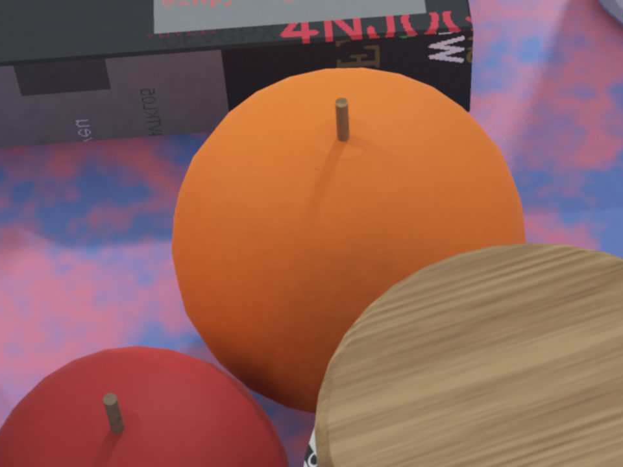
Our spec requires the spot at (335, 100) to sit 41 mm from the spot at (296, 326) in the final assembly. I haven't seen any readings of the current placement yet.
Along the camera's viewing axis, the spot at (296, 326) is 321 mm out.
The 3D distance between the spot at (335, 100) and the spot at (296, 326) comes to 47 mm.
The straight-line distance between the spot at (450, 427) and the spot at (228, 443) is 84 mm.
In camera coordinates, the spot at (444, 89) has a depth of 411 mm.
